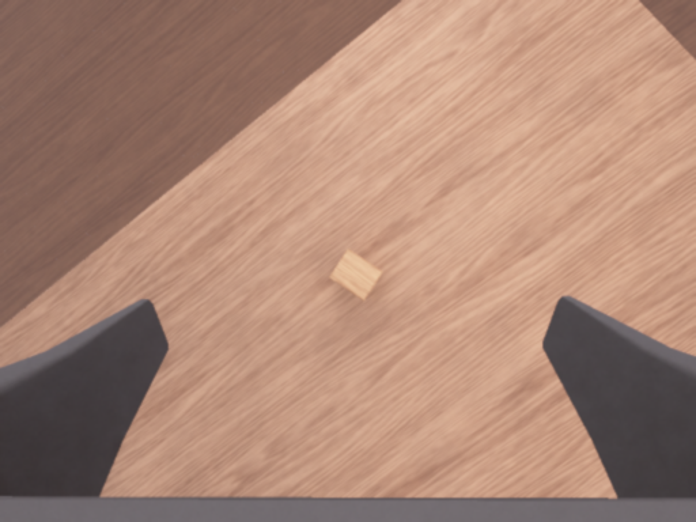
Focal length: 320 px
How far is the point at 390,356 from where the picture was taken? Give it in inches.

13.2 inches.

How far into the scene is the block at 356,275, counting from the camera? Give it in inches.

11.6 inches.

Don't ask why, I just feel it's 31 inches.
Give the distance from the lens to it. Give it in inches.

11.6 inches.

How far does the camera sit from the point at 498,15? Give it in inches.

13.2 inches.

